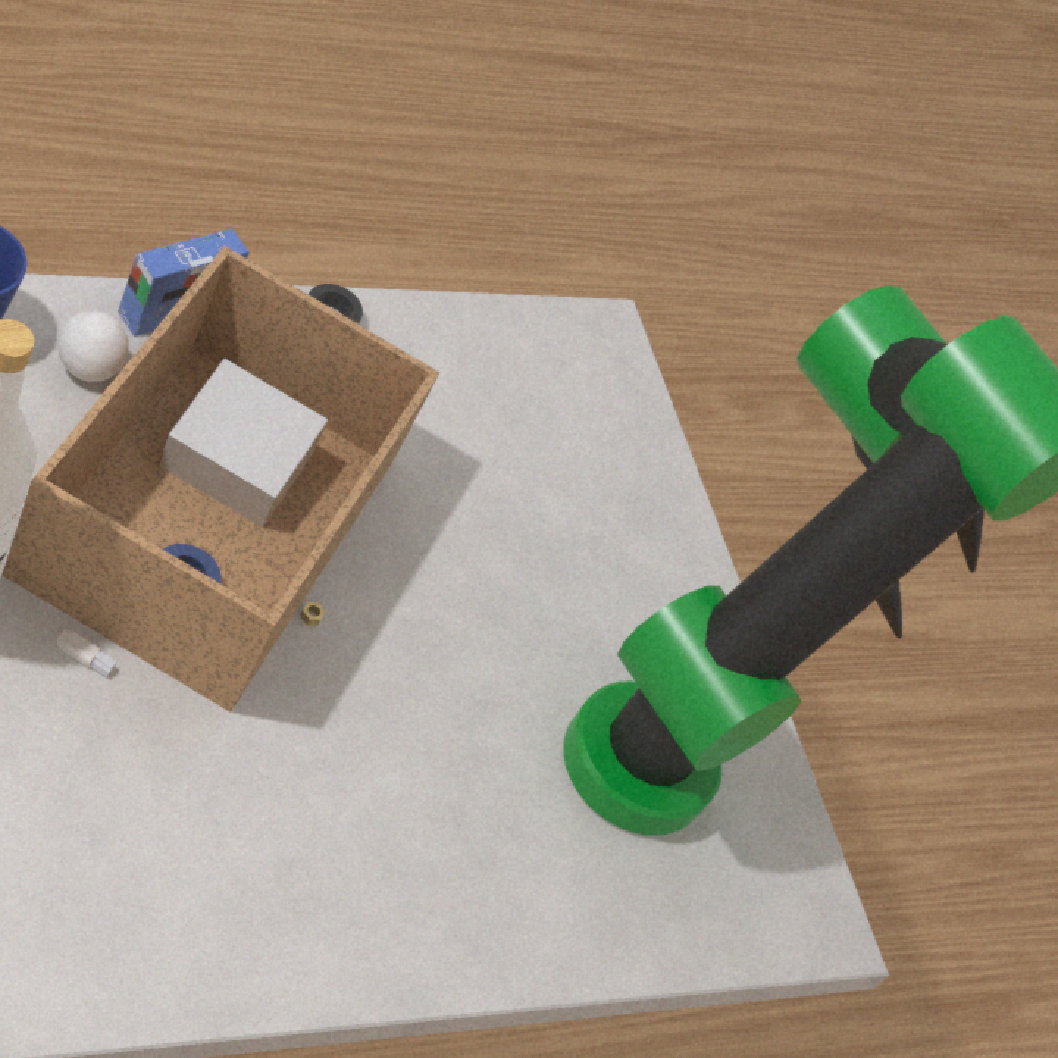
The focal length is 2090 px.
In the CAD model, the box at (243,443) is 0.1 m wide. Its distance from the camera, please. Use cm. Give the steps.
Real size ≈ 10.0 cm (given)
Endpoints: (187, 409), (297, 474)
Size in the image = √((297 - 187)² + (474 - 409)²) = 128 px
Distance from the camera = focal length · real size / size in the image = 2090 · 10.0 / 128 = 163.3 cm
